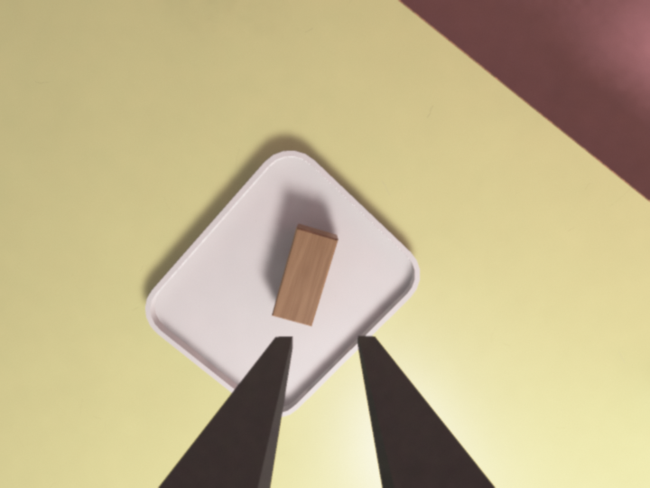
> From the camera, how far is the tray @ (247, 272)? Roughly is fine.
Roughly 26 centimeters.
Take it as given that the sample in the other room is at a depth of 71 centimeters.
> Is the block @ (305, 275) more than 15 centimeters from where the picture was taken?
yes
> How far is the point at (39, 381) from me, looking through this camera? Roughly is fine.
It's about 28 centimeters away.
